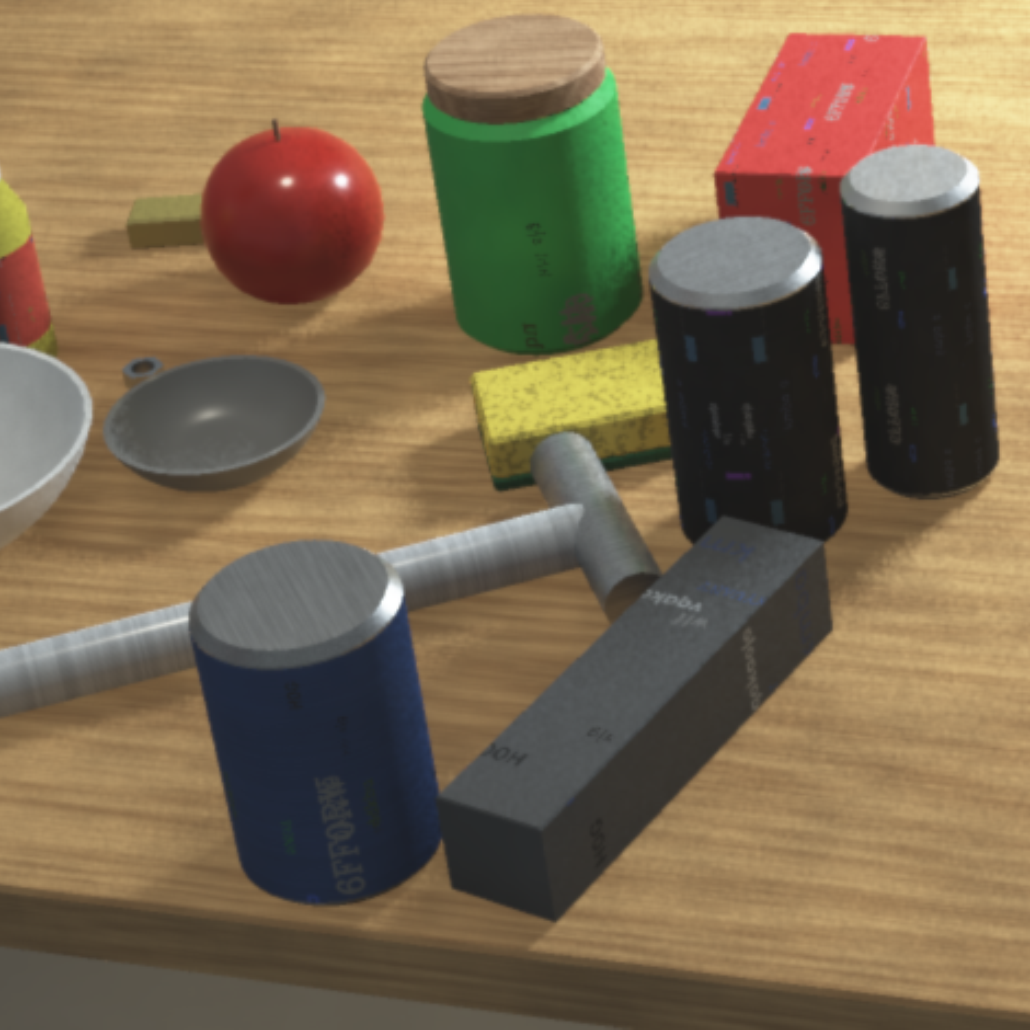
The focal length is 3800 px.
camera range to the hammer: 4.8ft
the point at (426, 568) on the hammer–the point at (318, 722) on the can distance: 0.6ft
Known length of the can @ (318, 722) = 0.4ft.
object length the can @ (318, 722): 0.4ft
